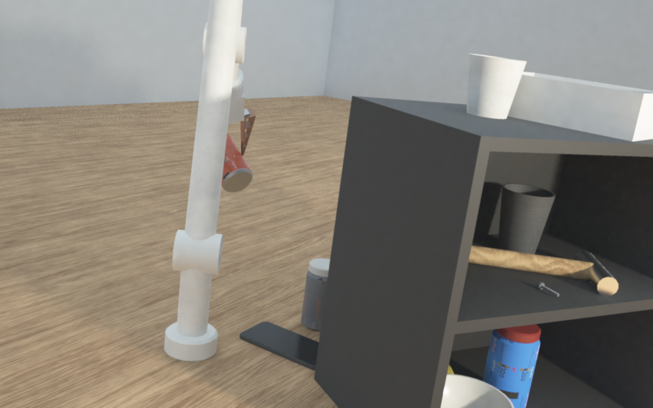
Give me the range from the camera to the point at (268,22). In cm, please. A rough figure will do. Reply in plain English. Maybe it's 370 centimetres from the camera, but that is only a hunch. Along the camera's viewing axis, the point at (268,22) is 424 centimetres out.
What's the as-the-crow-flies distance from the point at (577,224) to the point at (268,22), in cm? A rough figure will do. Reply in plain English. Taking depth into account, the point at (577,224) and the point at (268,22) are 344 centimetres apart.
